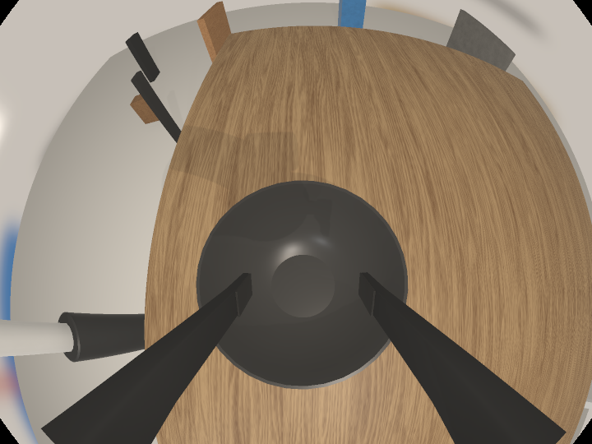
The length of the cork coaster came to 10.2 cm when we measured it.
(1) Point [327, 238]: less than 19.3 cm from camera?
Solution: no
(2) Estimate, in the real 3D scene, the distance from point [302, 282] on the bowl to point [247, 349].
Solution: 9.2 cm
